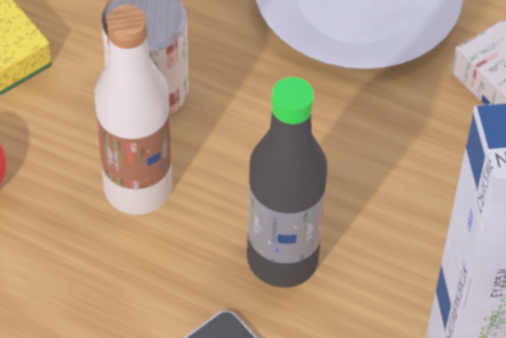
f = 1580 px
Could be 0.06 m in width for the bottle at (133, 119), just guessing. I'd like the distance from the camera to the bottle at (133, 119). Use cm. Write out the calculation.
Actual size ≈ 5.8 cm
Endpoints: (96, 112), (168, 106)
Size in pixels = √((168 − 96)² + (112 − 106)²) = 72 px
Distance from the camera = focal length × actual size / size in pixels = 1580 × 5.8 / 72 = 127.3 cm
